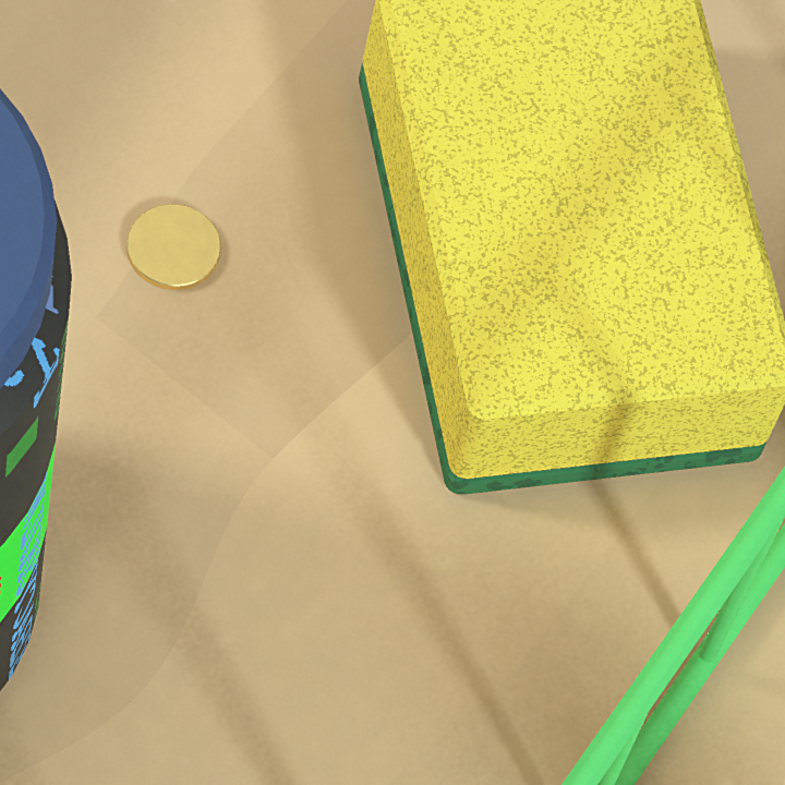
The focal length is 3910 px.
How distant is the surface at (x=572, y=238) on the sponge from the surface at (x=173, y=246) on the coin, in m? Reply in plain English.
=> The distance from the surface at (x=173, y=246) on the coin to the surface at (x=572, y=238) on the sponge is 0.08 metres.
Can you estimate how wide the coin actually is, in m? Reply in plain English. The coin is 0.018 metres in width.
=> The true width of the coin is 0.018 metres.
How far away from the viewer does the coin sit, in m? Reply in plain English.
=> Seen from the camera, the coin lies at a depth of 0.76 metres.
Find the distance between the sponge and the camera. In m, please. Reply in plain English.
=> In camera coordinates, the sponge has a depth of 0.728 metres.
